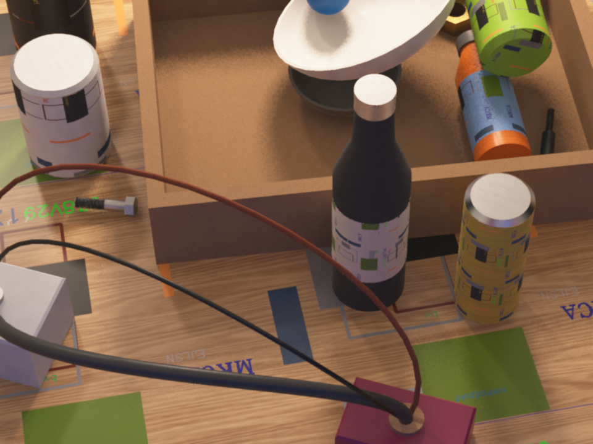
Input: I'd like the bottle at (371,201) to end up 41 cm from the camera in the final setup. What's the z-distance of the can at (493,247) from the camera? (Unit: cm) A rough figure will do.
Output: 116 cm
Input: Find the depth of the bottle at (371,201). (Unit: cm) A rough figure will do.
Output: 115 cm
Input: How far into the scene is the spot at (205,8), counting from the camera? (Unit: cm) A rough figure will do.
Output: 146 cm
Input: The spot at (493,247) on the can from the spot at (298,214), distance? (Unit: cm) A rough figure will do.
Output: 18 cm
